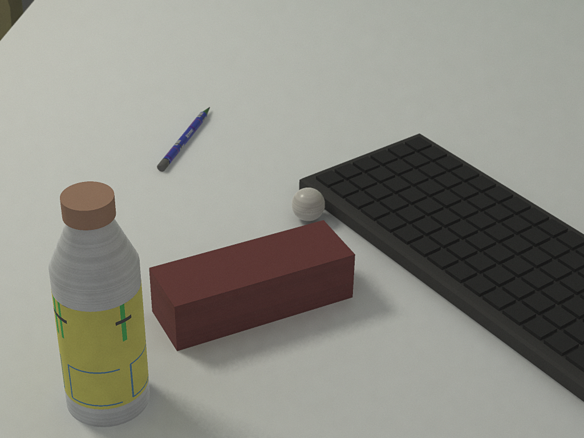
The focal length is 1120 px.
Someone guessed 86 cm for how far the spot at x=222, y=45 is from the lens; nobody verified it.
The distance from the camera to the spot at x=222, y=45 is 113.2 cm.
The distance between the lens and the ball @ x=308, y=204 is 85.7 cm.
